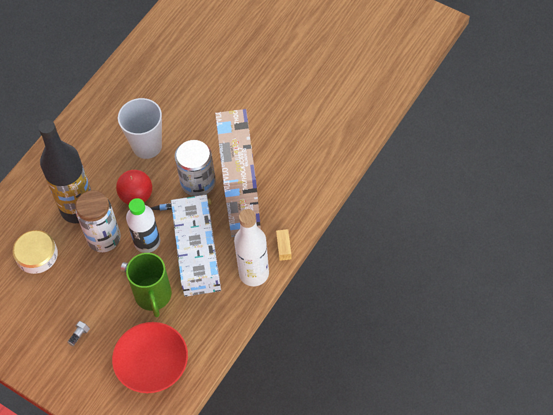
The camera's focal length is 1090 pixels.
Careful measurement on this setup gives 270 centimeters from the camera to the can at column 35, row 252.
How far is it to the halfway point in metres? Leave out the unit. 1.35
